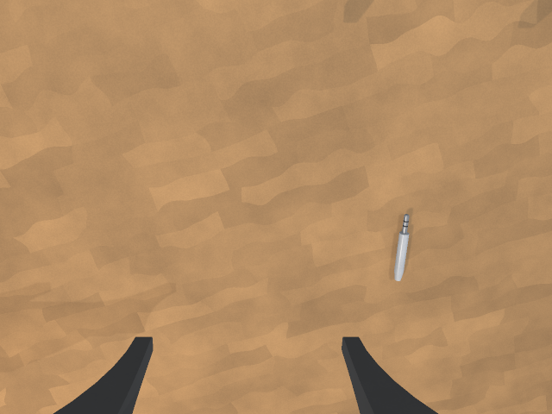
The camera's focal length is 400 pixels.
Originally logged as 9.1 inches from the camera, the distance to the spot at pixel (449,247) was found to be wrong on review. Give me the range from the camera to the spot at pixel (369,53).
around 9.5 inches

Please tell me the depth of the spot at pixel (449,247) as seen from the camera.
around 11.6 inches

